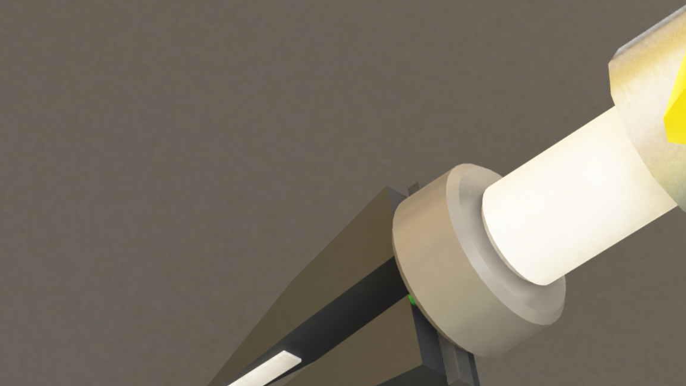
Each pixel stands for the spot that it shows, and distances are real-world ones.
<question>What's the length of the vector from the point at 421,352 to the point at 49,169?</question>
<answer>roughly 34.1 centimeters</answer>
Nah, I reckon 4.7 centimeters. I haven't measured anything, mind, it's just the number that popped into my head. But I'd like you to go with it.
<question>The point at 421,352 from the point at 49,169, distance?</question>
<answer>roughly 34.1 centimeters</answer>
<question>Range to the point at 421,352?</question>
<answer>roughly 91.5 centimeters</answer>
